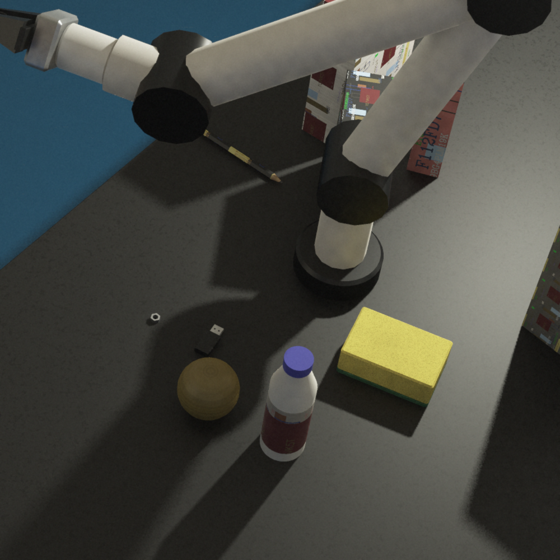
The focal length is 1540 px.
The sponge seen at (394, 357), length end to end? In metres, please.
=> 0.11 m
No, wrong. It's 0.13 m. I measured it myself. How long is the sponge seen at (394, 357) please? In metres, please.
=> 0.13 m
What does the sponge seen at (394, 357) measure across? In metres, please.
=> 0.09 m
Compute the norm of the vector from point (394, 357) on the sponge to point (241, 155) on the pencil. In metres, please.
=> 0.42 m
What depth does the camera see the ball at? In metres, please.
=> 1.89 m
